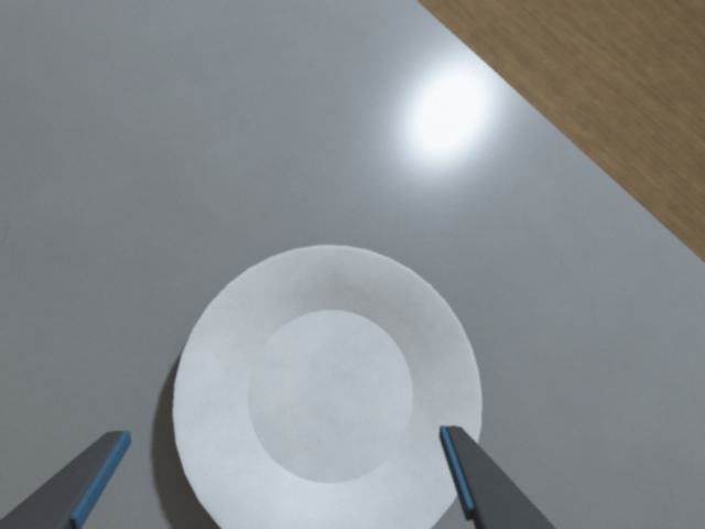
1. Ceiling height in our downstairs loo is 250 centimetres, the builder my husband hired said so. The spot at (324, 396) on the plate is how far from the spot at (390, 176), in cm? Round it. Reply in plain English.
Straight-line distance, the spot at (324, 396) on the plate to the spot at (390, 176): 17 centimetres.
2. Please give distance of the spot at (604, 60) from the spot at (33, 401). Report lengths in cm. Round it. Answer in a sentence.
Going straight from the spot at (604, 60) to the spot at (33, 401) covers 191 centimetres.
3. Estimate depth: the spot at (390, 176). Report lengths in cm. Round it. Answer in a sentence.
In camera coordinates, the spot at (390, 176) has a depth of 35 centimetres.
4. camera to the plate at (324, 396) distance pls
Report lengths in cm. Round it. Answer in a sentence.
The plate at (324, 396) sits 29 centimetres from the camera.
